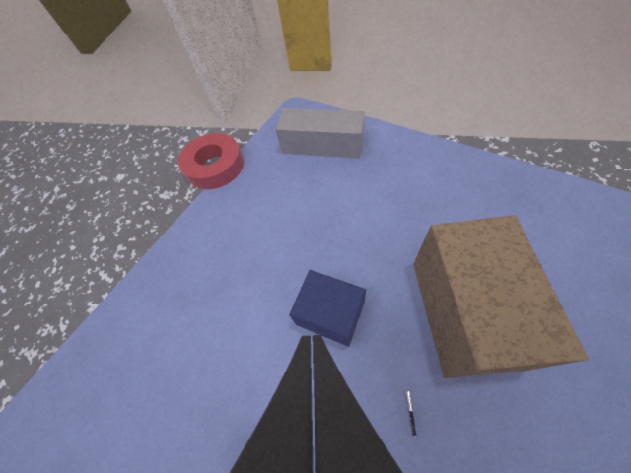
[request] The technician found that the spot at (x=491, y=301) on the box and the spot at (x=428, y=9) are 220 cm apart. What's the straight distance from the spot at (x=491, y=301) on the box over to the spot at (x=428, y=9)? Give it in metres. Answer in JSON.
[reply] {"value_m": 2.2}
